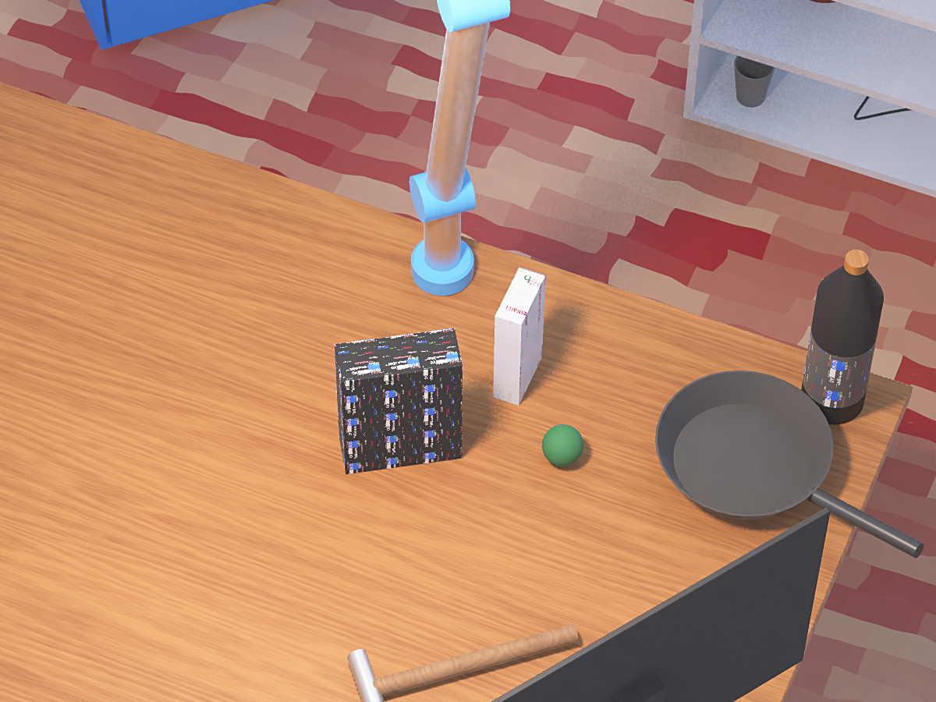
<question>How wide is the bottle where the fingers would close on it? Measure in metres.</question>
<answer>0.09 metres</answer>
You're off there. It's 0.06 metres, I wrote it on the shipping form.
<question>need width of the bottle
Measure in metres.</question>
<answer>0.06 metres</answer>
